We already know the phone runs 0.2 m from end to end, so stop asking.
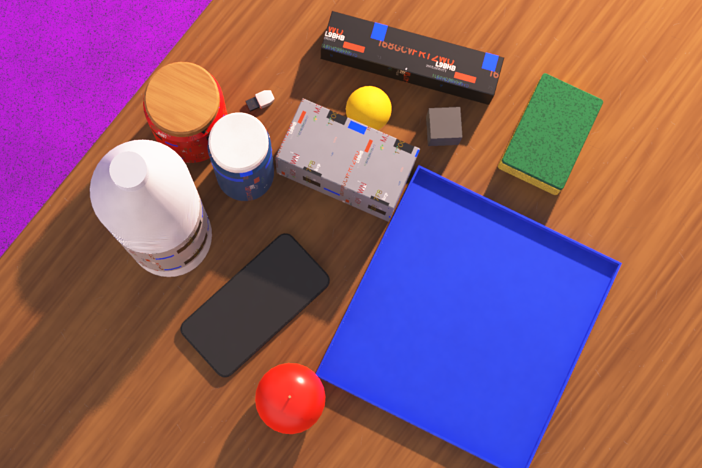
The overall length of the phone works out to 0.2 m.
